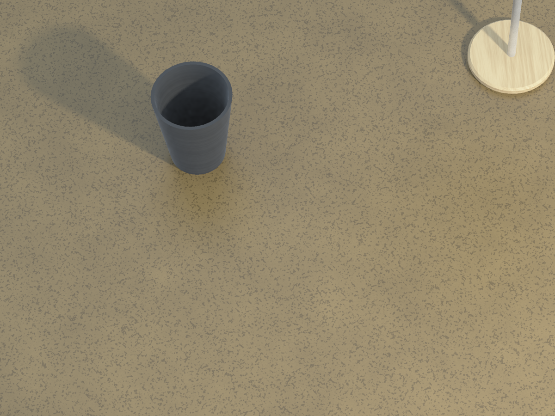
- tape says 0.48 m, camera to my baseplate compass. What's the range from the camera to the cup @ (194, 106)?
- about 1.79 m
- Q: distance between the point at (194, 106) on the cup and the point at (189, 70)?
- about 0.05 m
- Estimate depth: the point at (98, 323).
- about 1.72 m
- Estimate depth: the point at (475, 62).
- about 1.84 m
